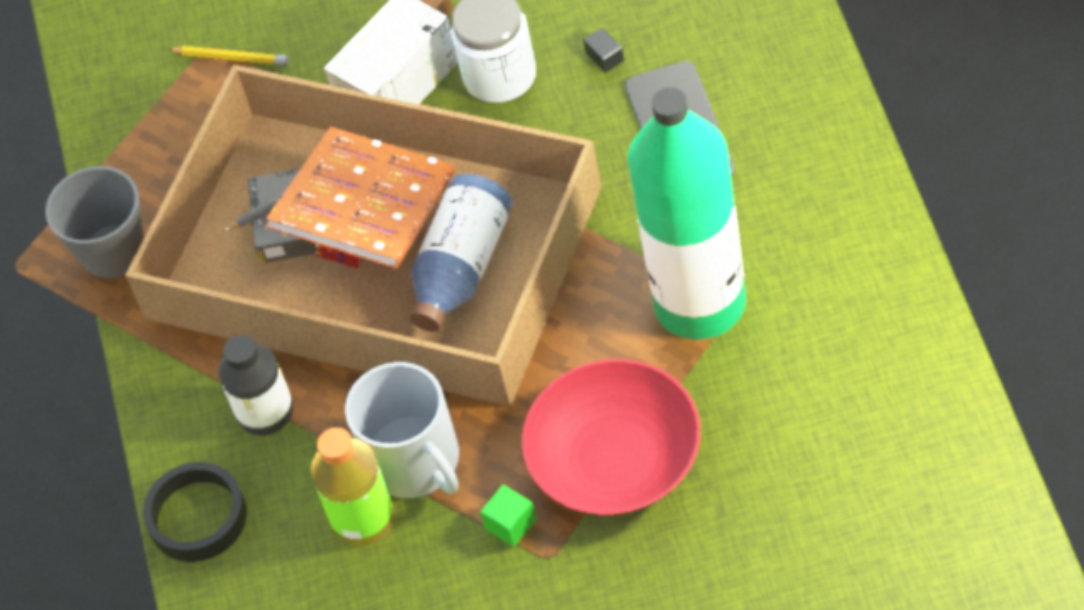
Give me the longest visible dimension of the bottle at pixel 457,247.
0.16 m

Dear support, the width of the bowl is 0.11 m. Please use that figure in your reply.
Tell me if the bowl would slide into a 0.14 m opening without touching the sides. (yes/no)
Yes

